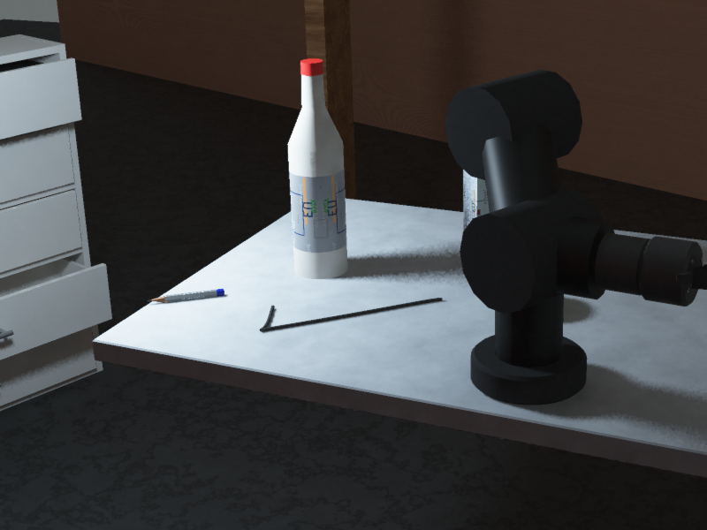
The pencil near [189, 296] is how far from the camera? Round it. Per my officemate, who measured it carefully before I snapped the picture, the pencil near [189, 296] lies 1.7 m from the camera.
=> 1.7 m.
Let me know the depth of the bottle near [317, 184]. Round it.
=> 1.7 m.
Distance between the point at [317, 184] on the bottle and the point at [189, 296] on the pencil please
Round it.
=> Straight line: 0.2 m.
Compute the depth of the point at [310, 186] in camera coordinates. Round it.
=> The depth is 1.7 m.
